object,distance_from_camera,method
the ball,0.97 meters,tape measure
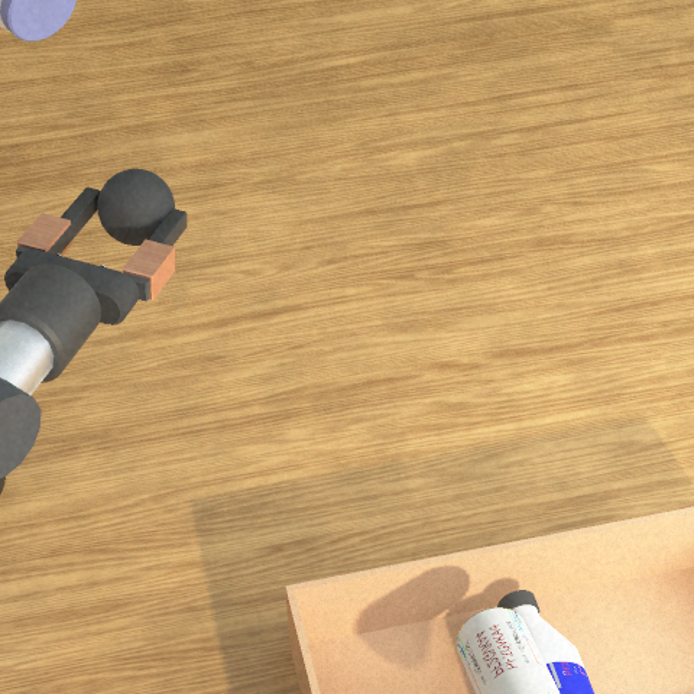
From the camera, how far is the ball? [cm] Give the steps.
Distance = 97.0 cm, as given
No estimate is needed, so the answer is 97.0 cm.
